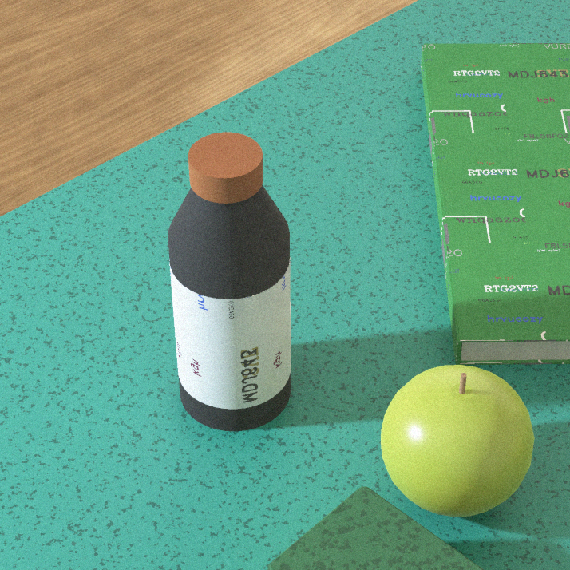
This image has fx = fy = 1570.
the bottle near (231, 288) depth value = 25.5 inches
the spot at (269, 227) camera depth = 25.5 inches
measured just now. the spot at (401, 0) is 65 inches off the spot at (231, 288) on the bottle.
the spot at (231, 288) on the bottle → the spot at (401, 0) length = 65 inches
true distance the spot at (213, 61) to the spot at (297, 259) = 53.9 inches
